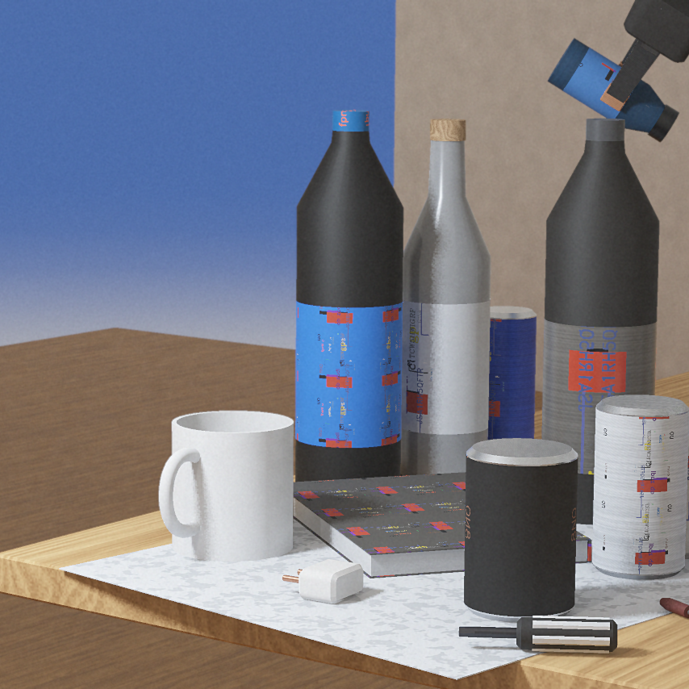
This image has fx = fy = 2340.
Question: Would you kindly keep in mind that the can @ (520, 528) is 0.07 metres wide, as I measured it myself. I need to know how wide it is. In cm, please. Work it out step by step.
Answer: Actual size = 7.0 cm (given)
There's nothing to calculate: the width is 7.0 cm.
